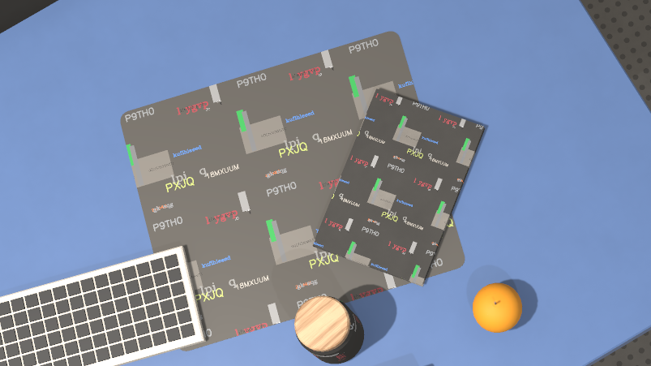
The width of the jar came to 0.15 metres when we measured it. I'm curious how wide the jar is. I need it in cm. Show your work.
Actual size = 15.0 cm (your figure)
No estimate is needed, so the answer is 15.0 cm.
